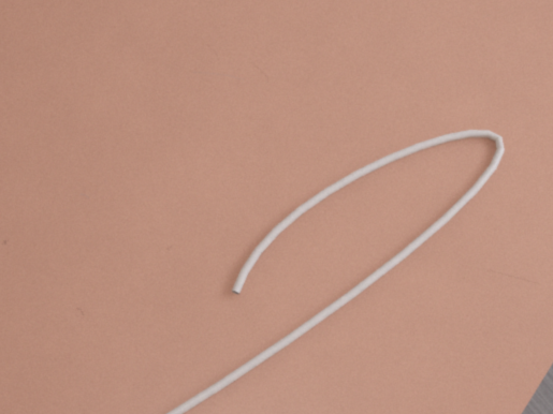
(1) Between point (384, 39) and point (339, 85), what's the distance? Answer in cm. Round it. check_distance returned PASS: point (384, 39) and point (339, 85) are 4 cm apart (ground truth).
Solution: 4 cm
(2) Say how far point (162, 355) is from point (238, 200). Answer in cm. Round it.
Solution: roughly 9 cm
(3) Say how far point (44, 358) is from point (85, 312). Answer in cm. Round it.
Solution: roughly 3 cm
